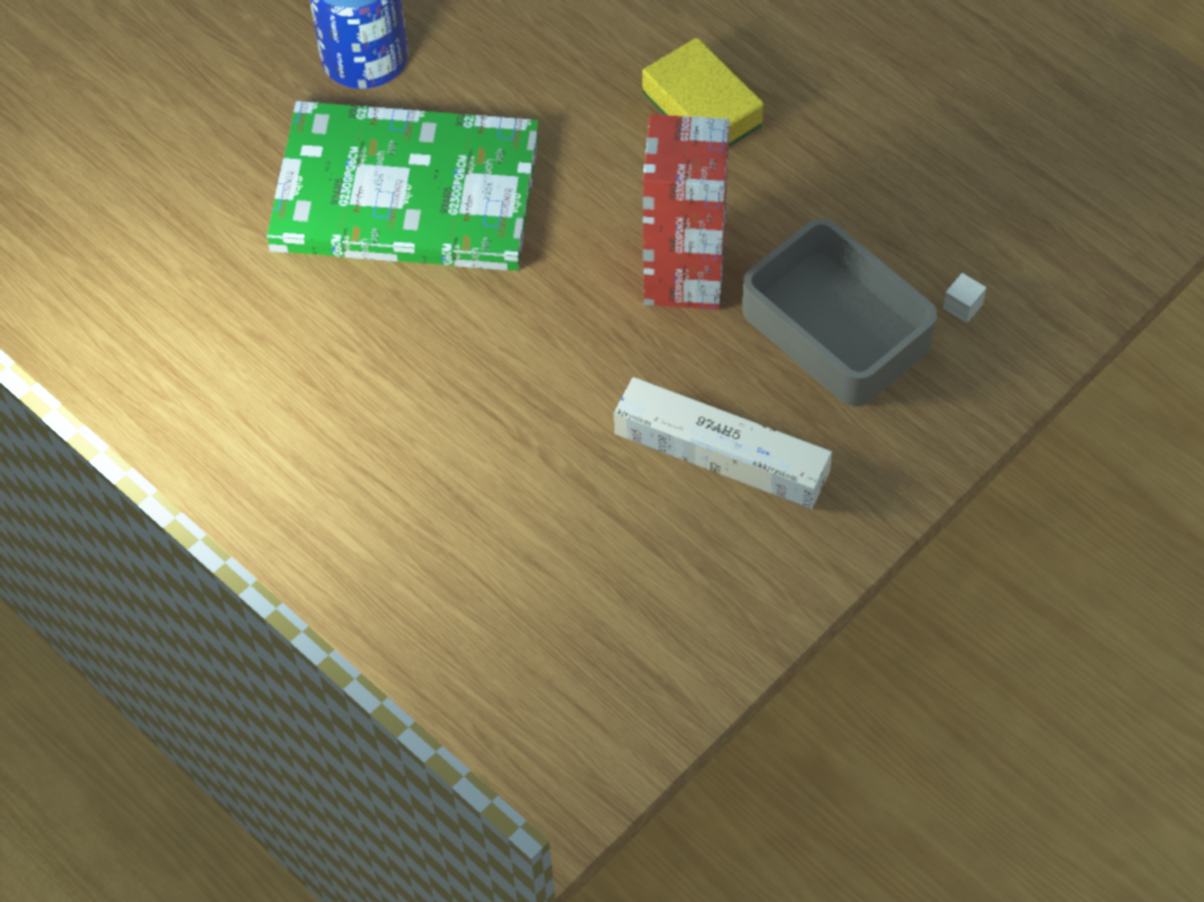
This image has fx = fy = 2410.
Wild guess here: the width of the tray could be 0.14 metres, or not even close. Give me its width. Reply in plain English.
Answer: The tray has a width of 0.17 metres.
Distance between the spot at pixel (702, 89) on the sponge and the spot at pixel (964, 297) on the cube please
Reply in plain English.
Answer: Measured point to point, the spot at pixel (702, 89) on the sponge and the spot at pixel (964, 297) on the cube are 0.35 metres apart.
